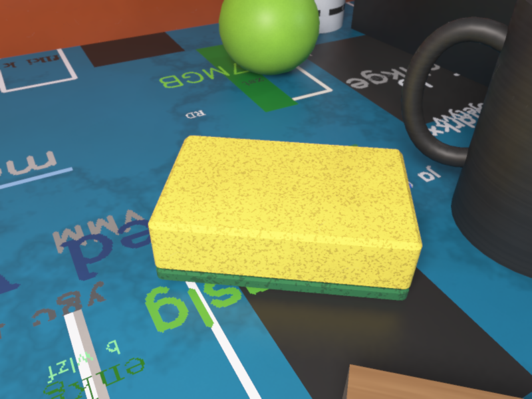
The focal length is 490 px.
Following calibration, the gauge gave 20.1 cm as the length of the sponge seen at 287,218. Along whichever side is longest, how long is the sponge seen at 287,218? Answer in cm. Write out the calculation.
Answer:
True span = 20.1 cm (your figure)
So the length is 20.1 cm.
